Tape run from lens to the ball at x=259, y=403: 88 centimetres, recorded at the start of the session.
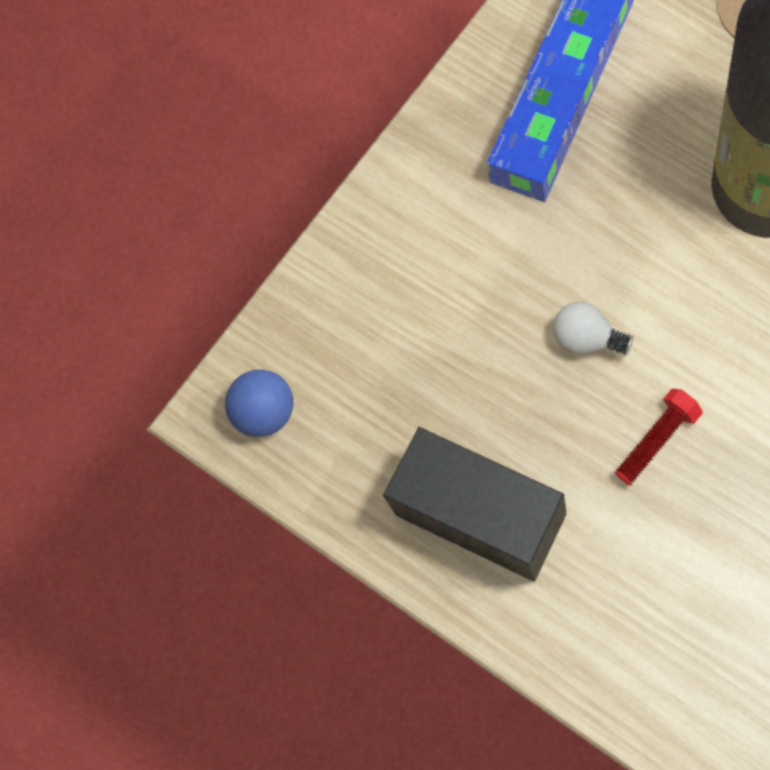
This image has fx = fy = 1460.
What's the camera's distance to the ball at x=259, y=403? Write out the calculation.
Depth = 88.0 cm, as given
So the depth is 88.0 cm.
